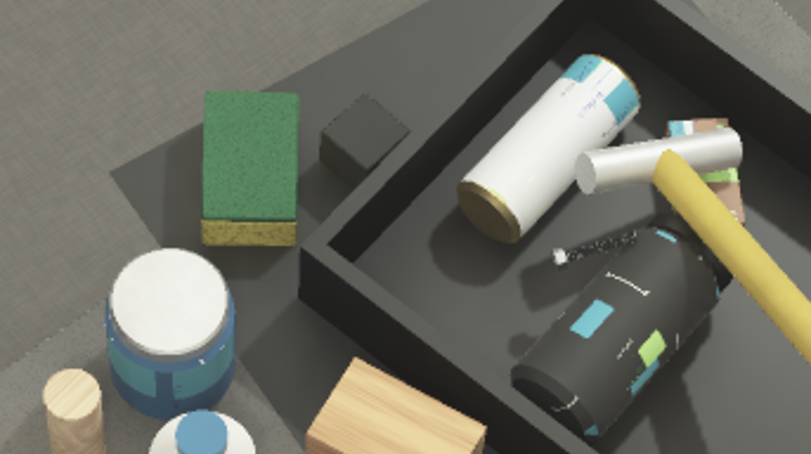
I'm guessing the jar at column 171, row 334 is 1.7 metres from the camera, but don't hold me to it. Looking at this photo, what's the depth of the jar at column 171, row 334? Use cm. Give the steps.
Physical size ≈ 7.4 cm
Endpoints: (107, 334), (232, 334)
Size in pixels = 232 - 107 = 125 px
Focal length ≈ 2990 px
Distance = focal length × physical size / size in pixels = 2990 × 7.4 / 125 = 177.0 cm
